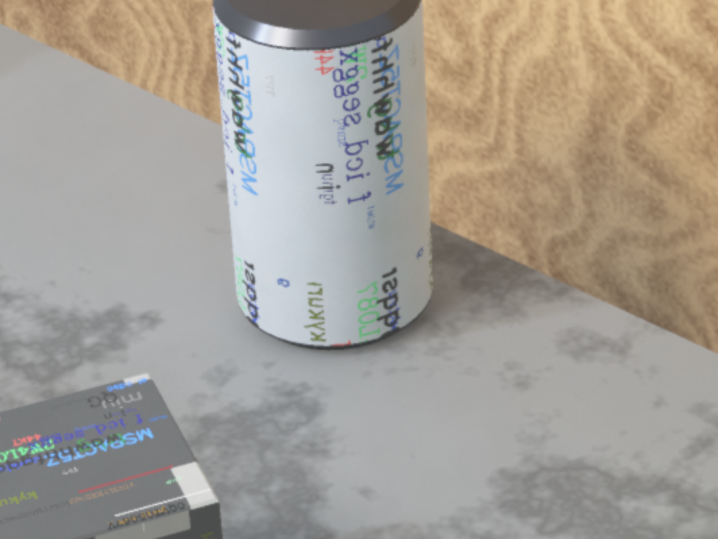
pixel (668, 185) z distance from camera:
1003 mm
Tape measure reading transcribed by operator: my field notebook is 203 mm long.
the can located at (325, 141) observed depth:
874 mm
